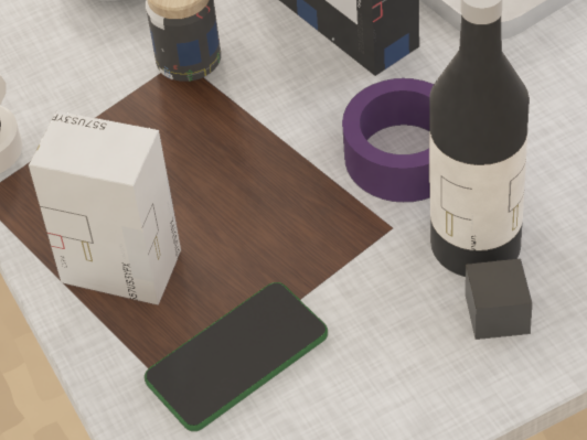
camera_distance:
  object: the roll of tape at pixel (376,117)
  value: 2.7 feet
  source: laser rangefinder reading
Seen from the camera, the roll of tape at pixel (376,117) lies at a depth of 2.7 feet.
